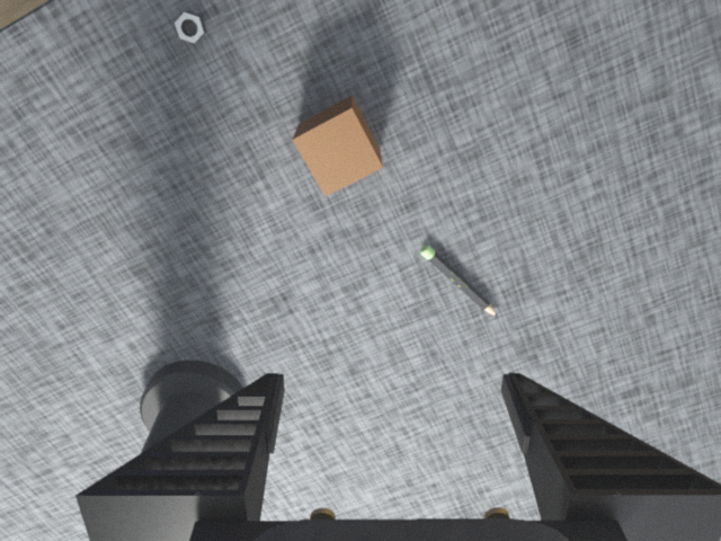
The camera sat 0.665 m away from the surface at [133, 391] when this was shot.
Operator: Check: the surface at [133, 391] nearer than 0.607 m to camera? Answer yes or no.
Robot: No.
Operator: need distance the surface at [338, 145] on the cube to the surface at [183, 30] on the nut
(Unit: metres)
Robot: 0.162 m.
